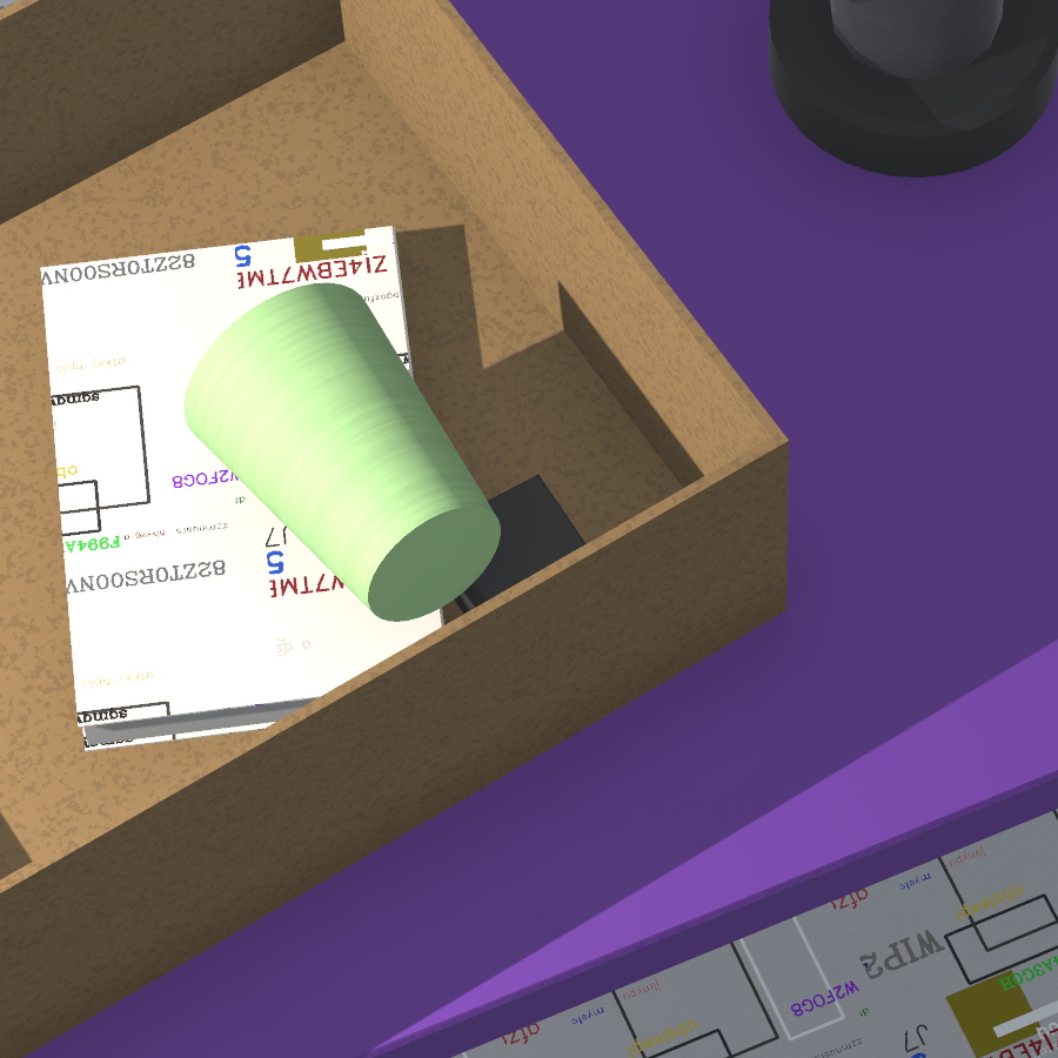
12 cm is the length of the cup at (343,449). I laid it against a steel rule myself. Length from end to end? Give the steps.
Physical span ≈ 12.0 cm (your figure)
There's nothing to calculate: the length is 12.0 cm.
